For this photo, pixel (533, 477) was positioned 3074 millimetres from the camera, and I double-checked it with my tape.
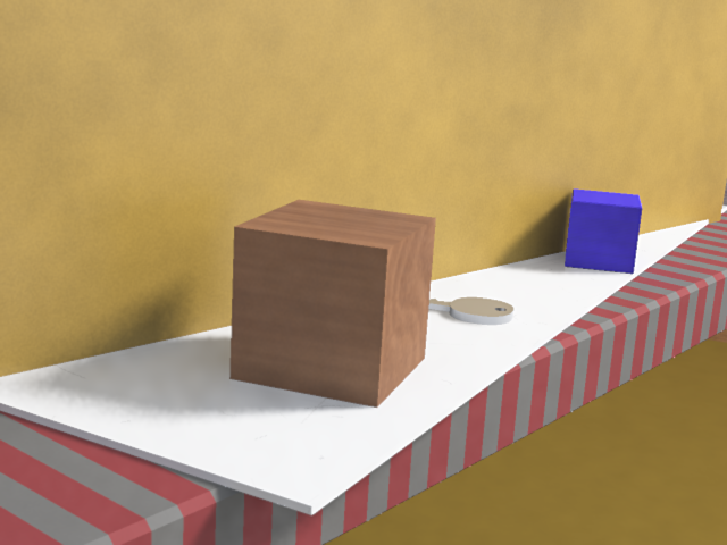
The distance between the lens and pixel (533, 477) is 3074 millimetres.
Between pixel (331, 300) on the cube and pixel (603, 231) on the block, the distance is 233 millimetres.
